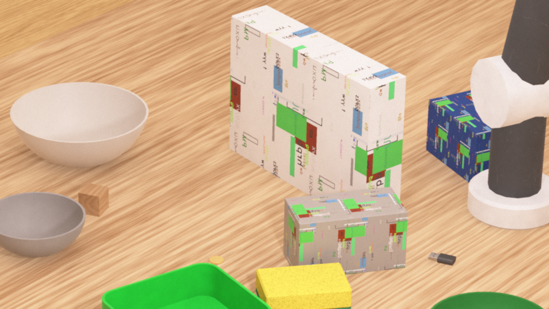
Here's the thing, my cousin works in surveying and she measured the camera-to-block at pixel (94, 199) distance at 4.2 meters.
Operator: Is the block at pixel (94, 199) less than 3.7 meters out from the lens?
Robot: No.
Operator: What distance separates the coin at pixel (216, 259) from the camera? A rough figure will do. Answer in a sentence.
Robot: The coin at pixel (216, 259) sits 4.1 meters from the camera.
